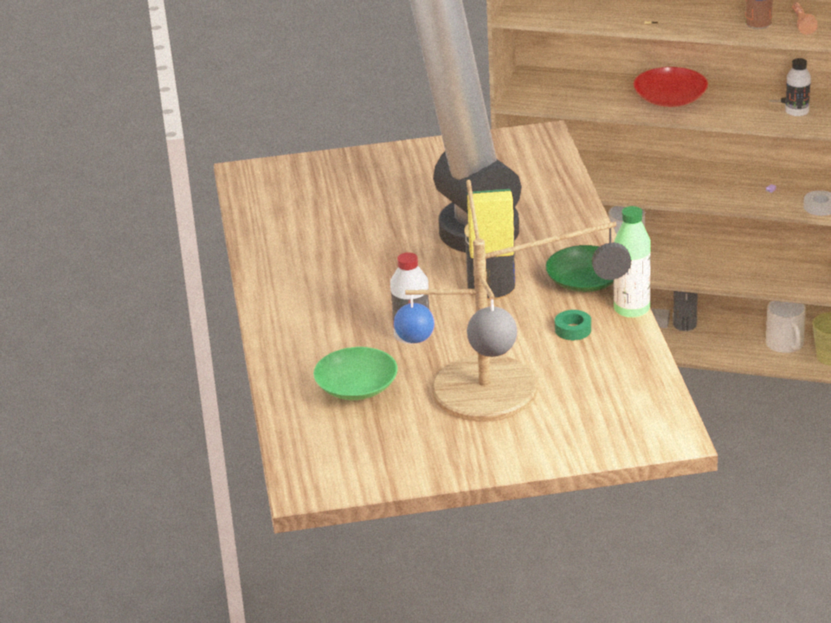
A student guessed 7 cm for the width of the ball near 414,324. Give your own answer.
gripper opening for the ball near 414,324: 6 cm
